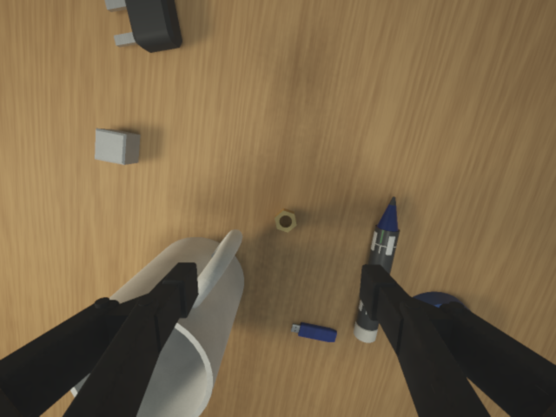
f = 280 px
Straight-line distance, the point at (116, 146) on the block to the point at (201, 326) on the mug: 140 millimetres.
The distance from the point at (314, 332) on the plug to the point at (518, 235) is 185 millimetres.
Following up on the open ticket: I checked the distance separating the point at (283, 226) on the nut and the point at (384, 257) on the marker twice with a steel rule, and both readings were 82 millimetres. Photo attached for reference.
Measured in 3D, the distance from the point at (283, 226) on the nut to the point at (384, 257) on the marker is 82 millimetres.
